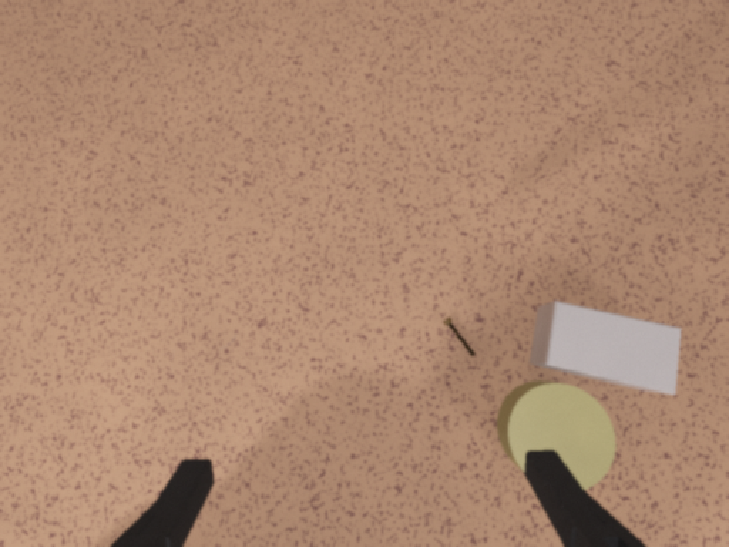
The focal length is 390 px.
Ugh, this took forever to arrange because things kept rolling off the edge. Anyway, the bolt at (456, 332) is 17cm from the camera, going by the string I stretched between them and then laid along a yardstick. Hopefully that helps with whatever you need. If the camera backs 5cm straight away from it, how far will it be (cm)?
It works out to 22cm.
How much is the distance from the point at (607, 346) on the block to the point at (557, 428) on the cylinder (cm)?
A straight line from the point at (607, 346) on the block to the point at (557, 428) on the cylinder would be 3.6cm long.
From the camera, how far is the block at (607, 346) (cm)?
The camera is separated from the block at (607, 346) by 14.7cm.
